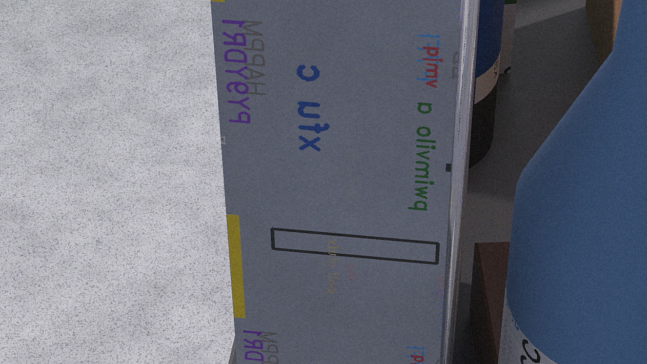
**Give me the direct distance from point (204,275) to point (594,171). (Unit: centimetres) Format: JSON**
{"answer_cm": 132.9}

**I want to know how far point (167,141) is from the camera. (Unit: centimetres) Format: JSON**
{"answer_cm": 188.9}

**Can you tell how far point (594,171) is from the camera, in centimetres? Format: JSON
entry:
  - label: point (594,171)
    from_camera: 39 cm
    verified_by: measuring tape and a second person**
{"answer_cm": 39}

